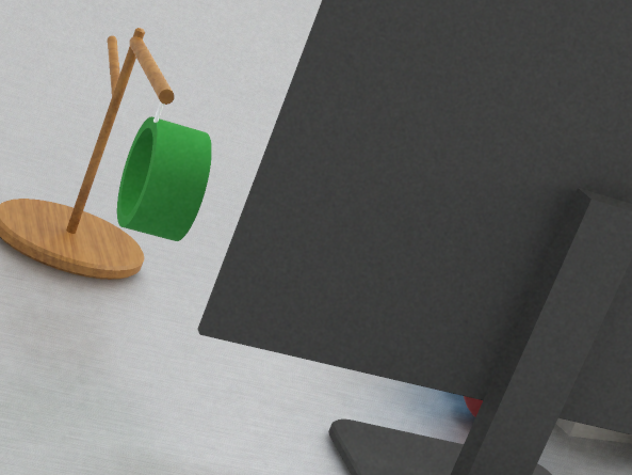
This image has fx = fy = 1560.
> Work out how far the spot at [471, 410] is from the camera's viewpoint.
1.452 m
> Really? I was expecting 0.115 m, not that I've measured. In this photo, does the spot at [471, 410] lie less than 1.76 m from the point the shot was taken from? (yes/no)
Yes
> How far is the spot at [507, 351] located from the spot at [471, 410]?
0.231 m
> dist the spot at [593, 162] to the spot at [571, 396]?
0.204 m
